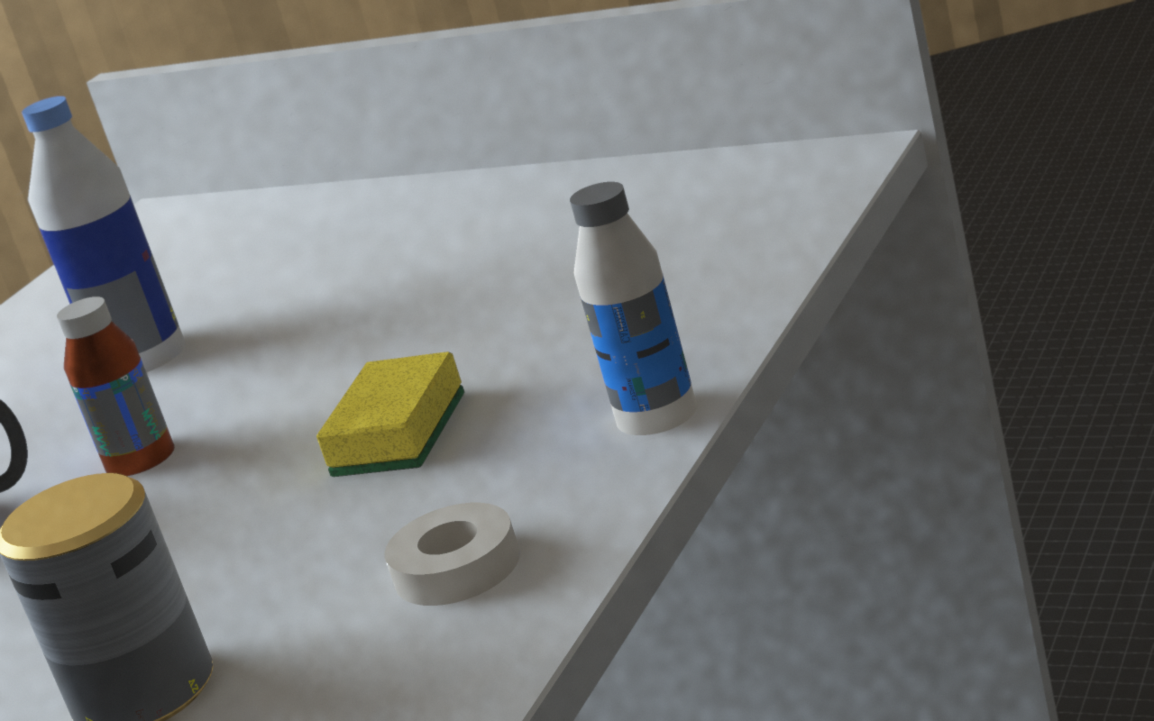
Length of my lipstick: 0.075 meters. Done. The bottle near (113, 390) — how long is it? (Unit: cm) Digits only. 11.3
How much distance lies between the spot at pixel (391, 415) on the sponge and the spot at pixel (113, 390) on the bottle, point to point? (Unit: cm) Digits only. 18.8
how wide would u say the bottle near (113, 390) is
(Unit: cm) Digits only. 4.5
